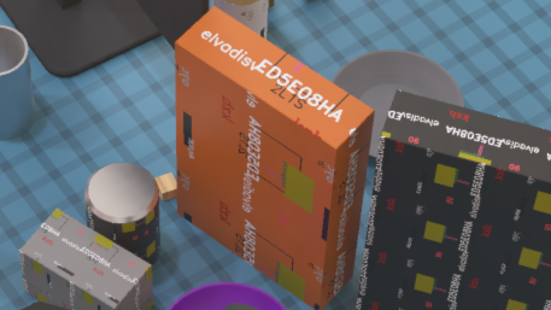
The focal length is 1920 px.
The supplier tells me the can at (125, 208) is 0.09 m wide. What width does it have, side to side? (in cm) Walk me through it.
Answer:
True size ~ 9.0 cm (as stated)
Answer: 9.0 cm
